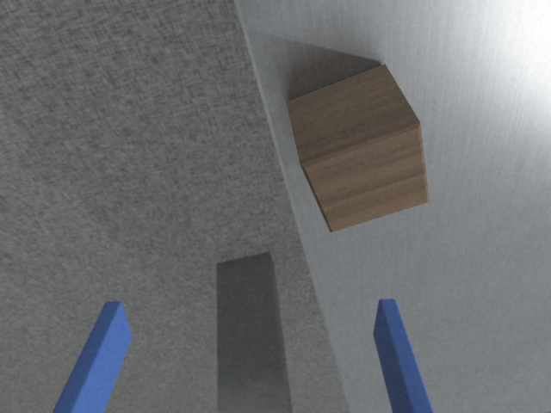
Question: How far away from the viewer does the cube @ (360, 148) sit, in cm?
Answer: Maybe 17 centimetres.

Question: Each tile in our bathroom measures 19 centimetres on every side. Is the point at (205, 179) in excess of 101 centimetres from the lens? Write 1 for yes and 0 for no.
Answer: 1

